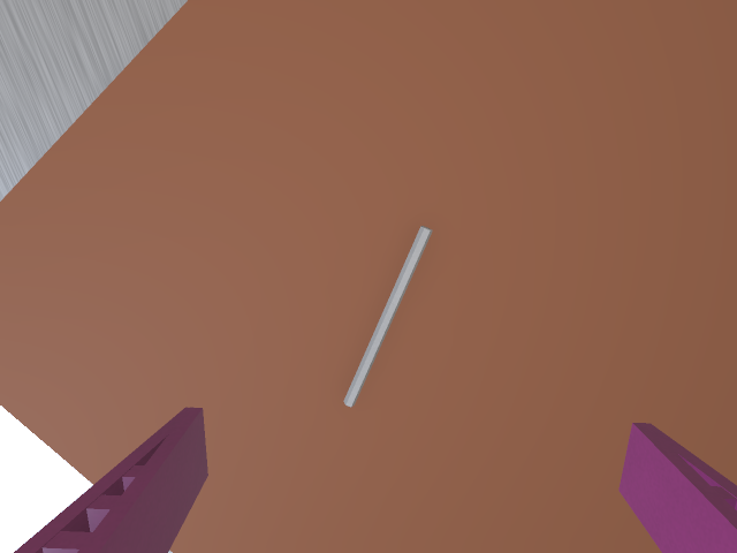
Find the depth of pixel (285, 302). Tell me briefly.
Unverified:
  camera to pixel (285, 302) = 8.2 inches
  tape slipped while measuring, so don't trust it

Its depth is about 6.6 inches.

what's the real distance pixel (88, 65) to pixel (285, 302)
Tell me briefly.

Roughly 4 inches.

